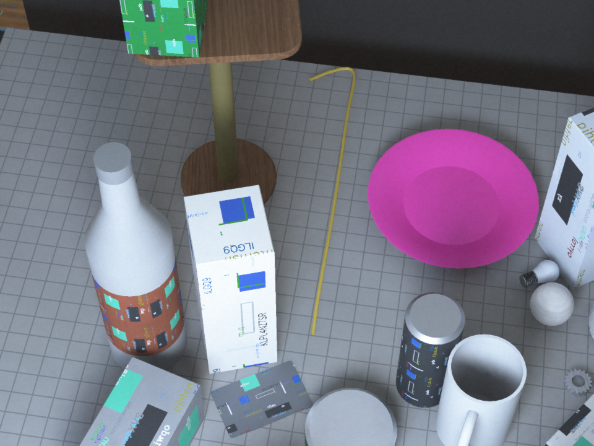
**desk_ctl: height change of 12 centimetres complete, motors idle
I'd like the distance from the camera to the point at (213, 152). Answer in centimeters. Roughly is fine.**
138 centimetres.

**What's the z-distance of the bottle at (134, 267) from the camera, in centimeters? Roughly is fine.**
108 centimetres.

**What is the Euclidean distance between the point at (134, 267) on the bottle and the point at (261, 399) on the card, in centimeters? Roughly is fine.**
22 centimetres.

